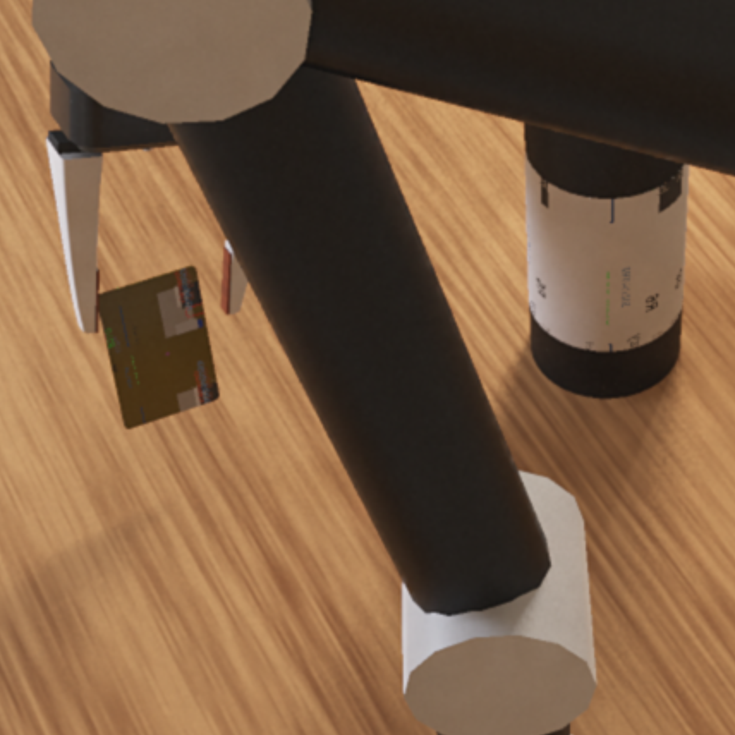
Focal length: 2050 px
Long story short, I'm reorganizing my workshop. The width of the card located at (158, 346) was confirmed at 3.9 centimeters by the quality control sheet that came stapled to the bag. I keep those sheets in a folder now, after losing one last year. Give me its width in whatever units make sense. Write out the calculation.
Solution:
Actual size ≈ 3.9 cm (given)
So the width is 3.9 cm.
